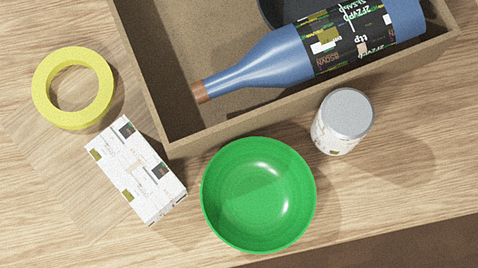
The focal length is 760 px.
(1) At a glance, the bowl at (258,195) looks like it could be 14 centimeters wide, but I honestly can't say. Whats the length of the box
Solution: 13.1 centimeters
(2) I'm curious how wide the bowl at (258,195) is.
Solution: 15 centimeters
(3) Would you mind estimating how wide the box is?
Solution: 6.6 centimeters
